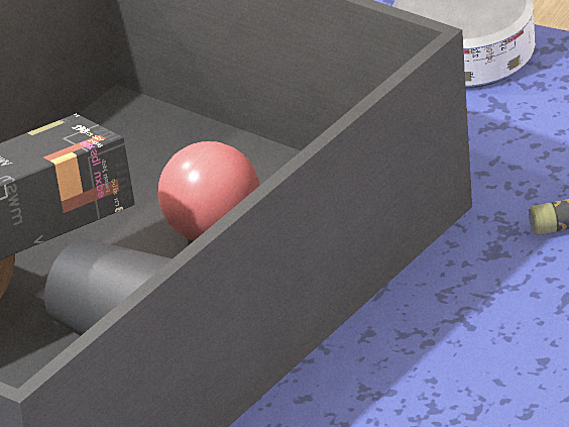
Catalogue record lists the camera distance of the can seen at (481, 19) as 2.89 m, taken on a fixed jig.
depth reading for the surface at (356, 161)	2.61 m
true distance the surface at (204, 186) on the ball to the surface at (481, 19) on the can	0.31 m
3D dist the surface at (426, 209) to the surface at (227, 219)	0.25 m
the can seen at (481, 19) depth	2.89 m
